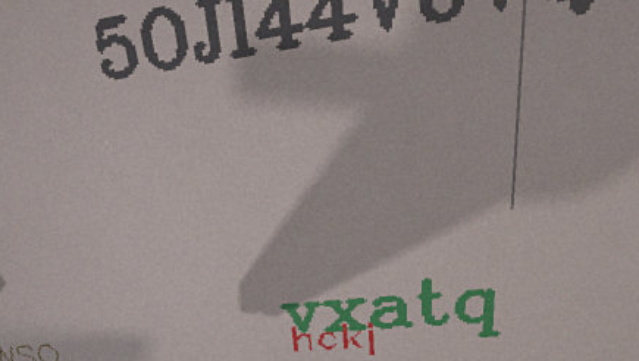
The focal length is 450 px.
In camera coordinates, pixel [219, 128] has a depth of 5 inches.
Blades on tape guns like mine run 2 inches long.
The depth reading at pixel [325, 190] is 5 inches.
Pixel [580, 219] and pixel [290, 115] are 3 inches apart.
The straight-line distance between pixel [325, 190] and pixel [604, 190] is 3 inches.
